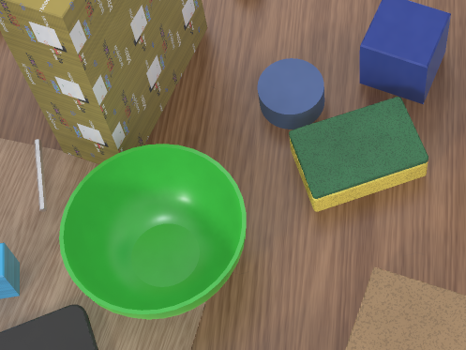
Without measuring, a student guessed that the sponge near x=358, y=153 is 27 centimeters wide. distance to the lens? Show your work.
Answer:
Real size ~ 6.8 cm
Edge pixels: (346, 112), (372, 193)
Size in pixels = sqrt((372 - 346)**2 + (193 - 112)**2) = 85 px
Focal length ~ 990 px
Distance from the camera = focal length * real size / size in pixels = 990 * 6.8 / 85 = 79.2 cm
